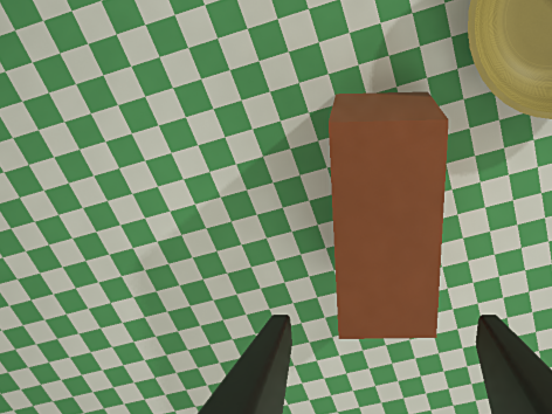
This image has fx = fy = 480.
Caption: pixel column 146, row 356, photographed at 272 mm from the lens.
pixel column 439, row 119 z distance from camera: 146 mm
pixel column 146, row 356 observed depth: 272 mm
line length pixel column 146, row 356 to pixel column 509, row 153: 213 mm
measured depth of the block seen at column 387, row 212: 162 mm
